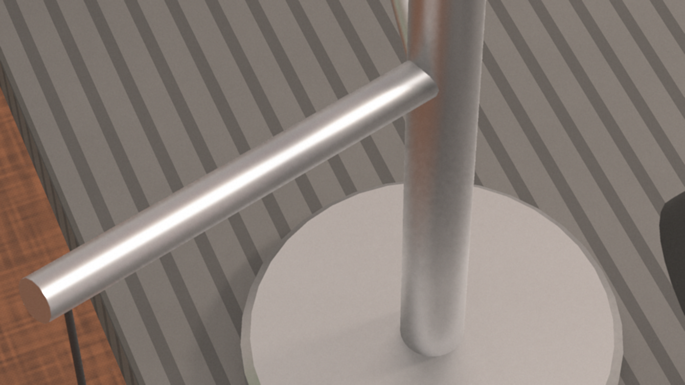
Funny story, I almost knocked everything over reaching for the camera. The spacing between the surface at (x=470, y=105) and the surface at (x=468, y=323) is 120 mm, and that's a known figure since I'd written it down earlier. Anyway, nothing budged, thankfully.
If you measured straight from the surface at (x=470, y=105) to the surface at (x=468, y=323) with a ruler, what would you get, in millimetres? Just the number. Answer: 120
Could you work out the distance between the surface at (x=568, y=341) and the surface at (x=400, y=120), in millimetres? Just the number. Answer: 107
